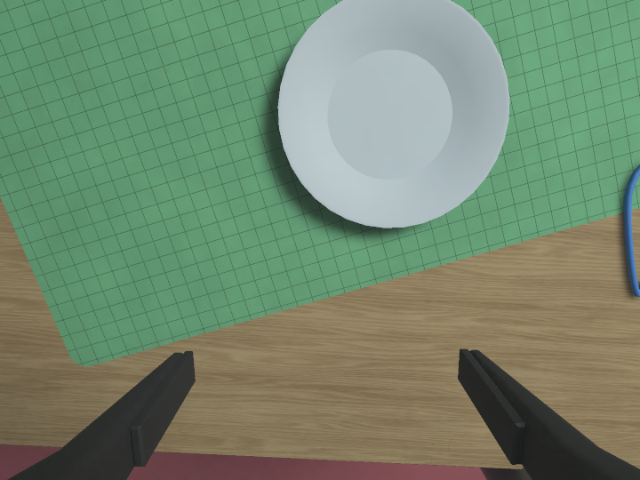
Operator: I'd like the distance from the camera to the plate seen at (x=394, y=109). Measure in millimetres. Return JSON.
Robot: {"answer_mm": 345}
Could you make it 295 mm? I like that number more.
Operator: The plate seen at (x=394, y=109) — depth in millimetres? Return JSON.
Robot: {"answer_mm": 345}
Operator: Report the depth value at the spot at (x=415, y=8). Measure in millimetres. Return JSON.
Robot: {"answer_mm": 319}
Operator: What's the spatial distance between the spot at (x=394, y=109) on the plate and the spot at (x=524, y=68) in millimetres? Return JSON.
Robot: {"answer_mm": 120}
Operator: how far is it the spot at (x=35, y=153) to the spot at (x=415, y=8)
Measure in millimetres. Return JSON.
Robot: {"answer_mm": 357}
